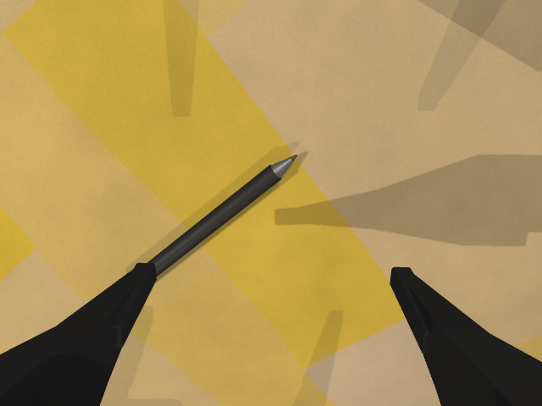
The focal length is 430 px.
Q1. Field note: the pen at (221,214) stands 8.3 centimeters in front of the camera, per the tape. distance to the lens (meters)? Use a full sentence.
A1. Measured from the camera, the pen at (221,214) is 0.083 meters away.

